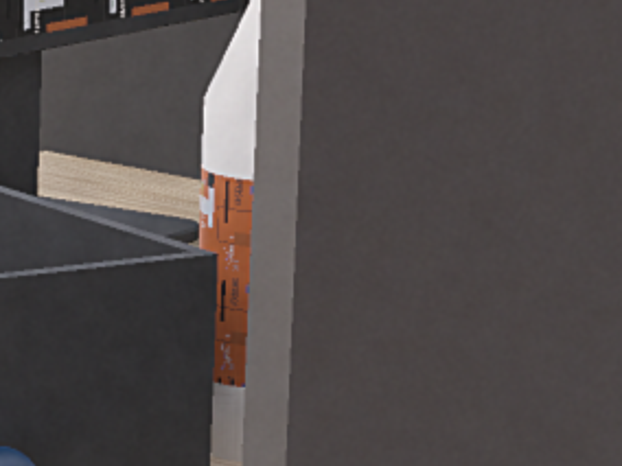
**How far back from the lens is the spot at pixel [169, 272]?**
approx. 6.1 ft

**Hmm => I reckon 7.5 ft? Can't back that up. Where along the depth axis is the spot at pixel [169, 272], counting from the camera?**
approx. 6.1 ft

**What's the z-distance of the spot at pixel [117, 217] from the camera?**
approx. 8.3 ft

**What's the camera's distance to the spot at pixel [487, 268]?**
approx. 4.6 ft

